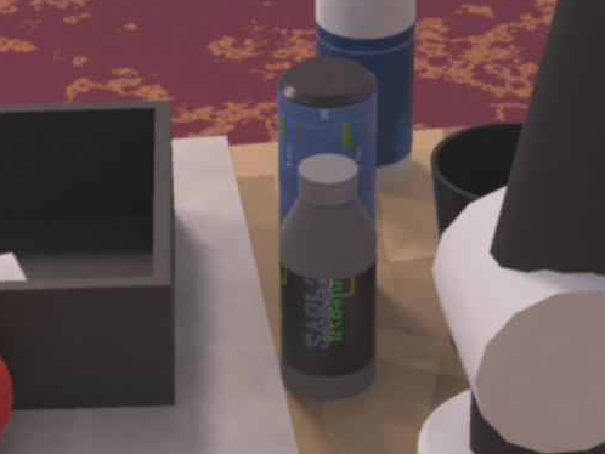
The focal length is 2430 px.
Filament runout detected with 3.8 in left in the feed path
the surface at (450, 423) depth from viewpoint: 47.1 in
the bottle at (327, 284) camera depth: 48.6 in
